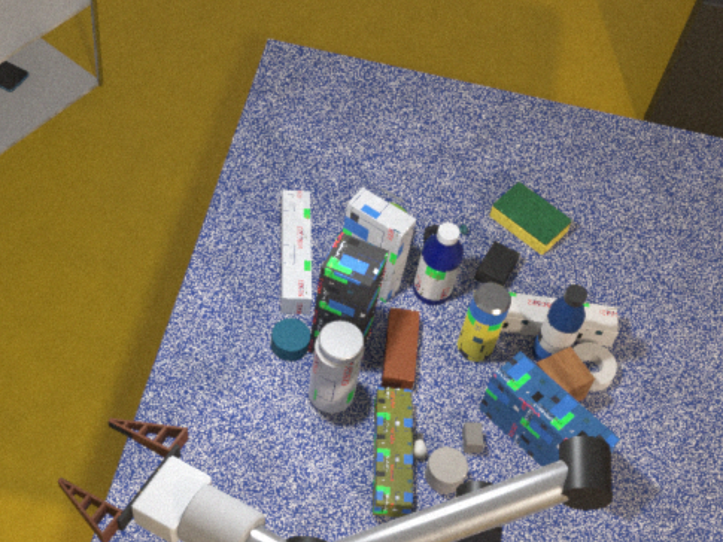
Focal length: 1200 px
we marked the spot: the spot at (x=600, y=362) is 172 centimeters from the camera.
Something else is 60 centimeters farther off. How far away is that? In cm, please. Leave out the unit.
232
